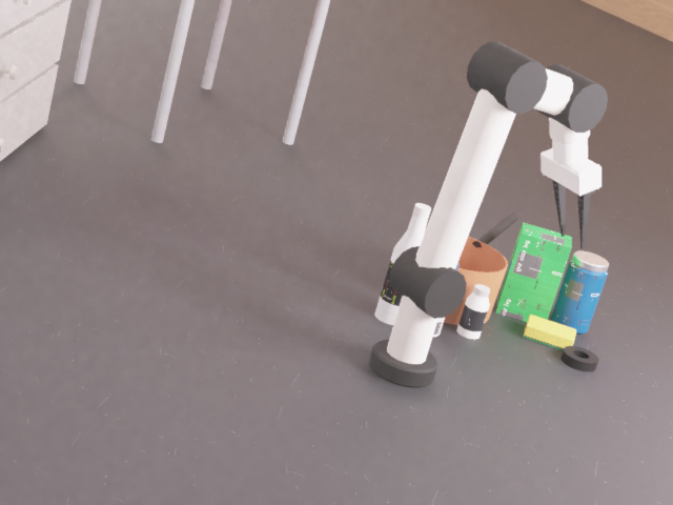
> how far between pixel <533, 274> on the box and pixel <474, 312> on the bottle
0.2 meters.
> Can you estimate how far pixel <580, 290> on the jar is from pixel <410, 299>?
0.55 meters.
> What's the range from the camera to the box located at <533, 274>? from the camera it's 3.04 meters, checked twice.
3.04 meters.
